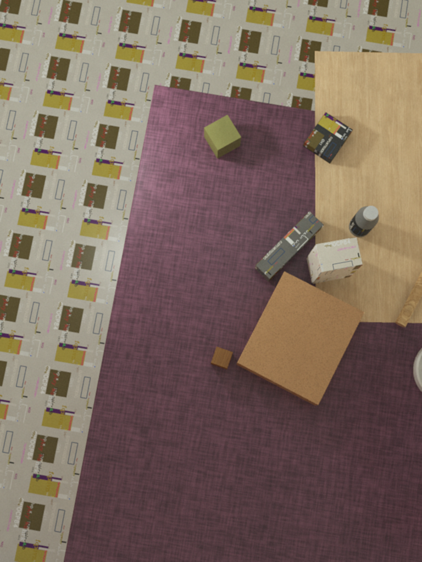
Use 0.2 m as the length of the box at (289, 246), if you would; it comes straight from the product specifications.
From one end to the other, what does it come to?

0.2 m

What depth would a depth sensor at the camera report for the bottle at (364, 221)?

Approx. 1.99 m

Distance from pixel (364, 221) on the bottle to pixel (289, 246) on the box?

Approx. 0.19 m

